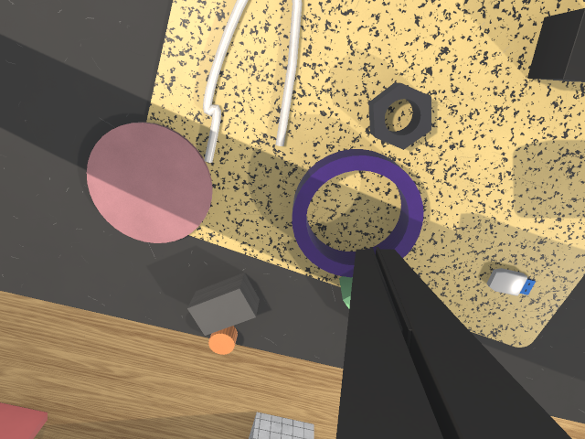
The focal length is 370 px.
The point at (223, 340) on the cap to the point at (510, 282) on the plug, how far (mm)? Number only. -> 252
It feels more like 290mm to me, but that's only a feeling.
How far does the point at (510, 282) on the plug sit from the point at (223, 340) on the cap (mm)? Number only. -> 252
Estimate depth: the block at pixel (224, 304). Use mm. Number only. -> 308
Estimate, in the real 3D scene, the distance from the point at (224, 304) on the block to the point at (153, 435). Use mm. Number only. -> 1695
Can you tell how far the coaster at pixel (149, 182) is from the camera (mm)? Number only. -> 293
